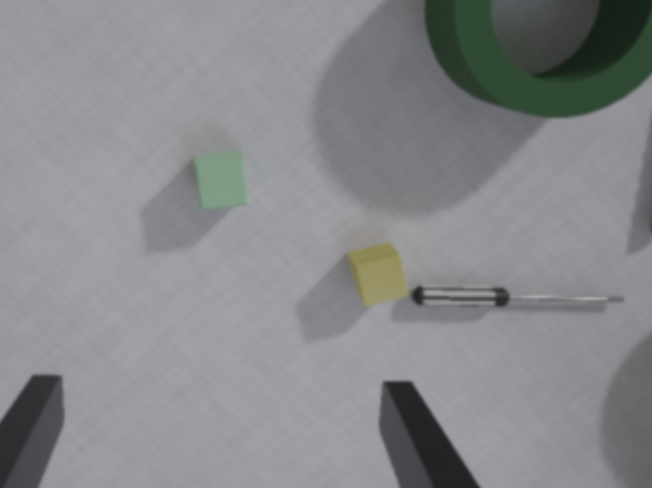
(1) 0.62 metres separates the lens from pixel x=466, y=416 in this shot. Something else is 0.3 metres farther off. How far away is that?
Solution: That would be 0.92 metres.
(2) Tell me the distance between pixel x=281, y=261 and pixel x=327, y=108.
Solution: 0.121 metres
